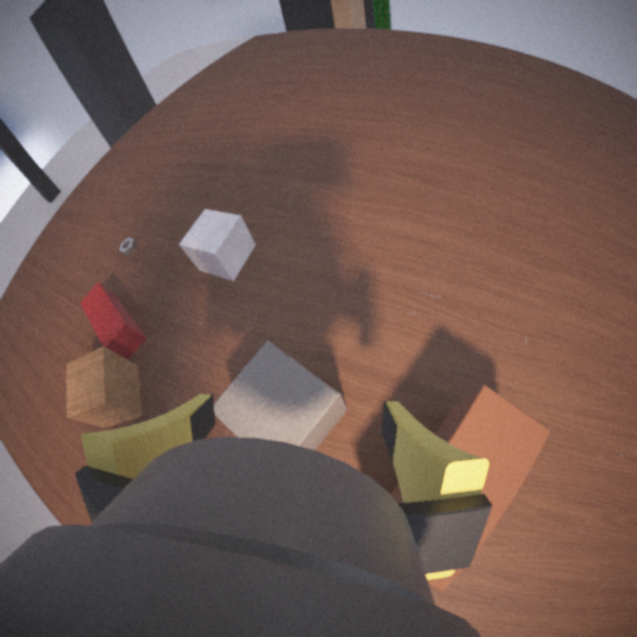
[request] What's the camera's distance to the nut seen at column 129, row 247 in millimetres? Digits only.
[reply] 329
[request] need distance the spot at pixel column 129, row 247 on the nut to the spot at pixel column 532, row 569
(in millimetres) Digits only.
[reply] 498
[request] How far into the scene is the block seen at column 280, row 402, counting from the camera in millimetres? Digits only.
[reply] 179
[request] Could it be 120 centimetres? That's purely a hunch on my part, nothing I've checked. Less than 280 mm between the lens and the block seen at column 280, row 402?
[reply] Yes.
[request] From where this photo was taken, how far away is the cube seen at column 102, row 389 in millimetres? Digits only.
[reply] 208
